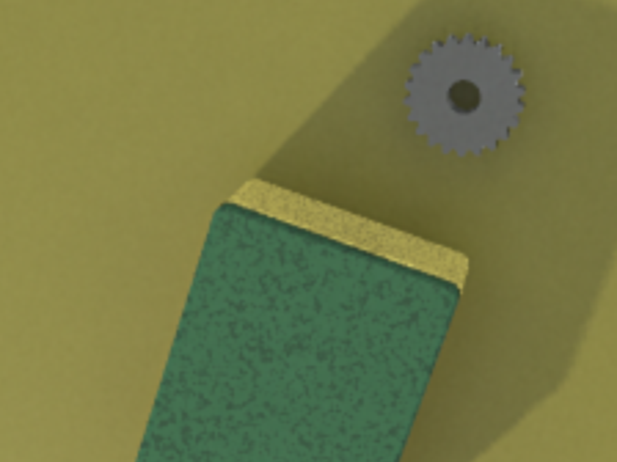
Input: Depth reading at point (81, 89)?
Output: 42.4 cm.
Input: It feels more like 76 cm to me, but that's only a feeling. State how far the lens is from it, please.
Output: 42.4 cm.
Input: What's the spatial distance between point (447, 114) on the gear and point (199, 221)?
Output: 7.9 cm.
